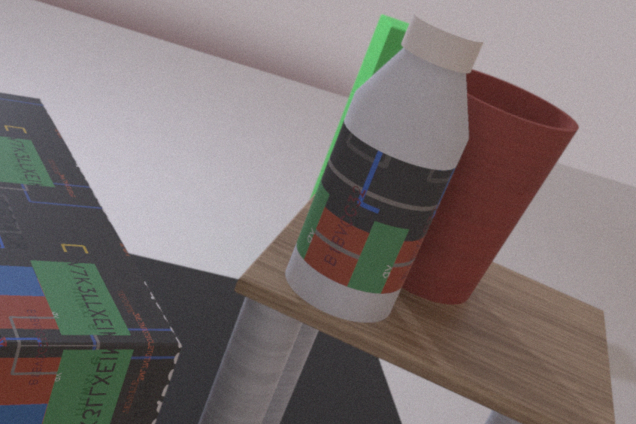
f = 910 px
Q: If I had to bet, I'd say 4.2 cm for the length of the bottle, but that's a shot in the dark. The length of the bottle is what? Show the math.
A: Distance ~ 36.8 cm
Edges: (332, 314), (449, 21)
Size in pixels = sqrt((449 - 332)**2 + (314 - 21)**2) = 315 px
Actual size = distance * size in pixels / focal length = 36.8 * 315 / 910 = 12.7 cm
